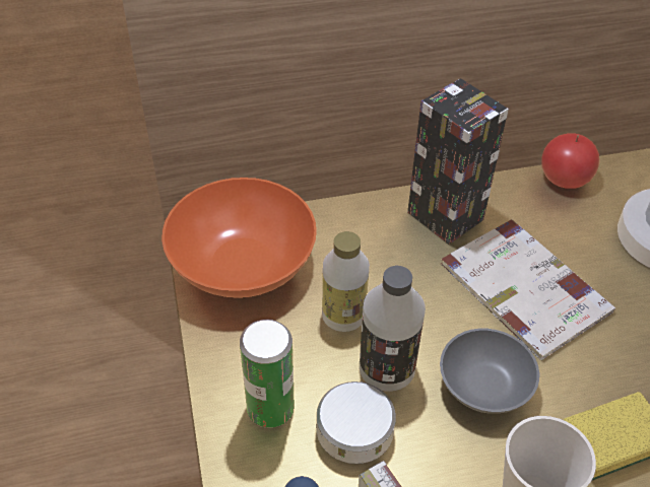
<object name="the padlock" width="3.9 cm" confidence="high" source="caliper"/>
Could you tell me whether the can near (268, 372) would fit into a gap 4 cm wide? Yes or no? No
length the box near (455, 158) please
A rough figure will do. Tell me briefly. It's 21 cm long.
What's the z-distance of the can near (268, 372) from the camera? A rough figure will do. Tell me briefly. 83 cm.
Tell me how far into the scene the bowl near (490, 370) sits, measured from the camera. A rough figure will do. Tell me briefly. 97 cm or so.
